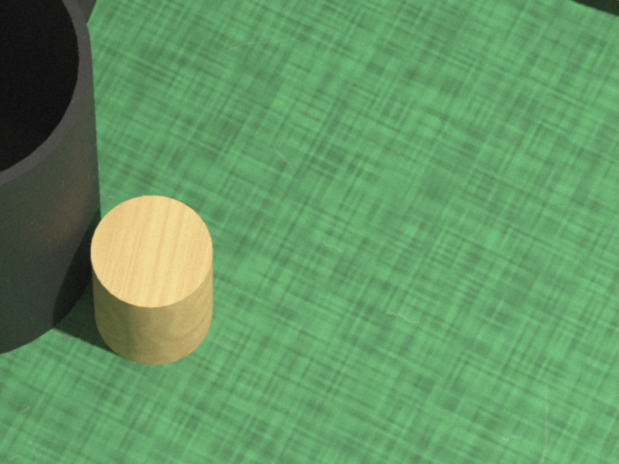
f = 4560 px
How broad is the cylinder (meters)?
0.029
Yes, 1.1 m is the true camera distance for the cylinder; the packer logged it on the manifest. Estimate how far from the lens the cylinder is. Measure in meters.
1.1
